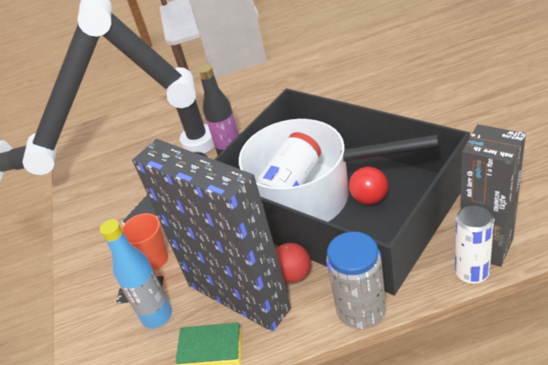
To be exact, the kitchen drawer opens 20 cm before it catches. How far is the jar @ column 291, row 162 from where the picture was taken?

110.3 cm

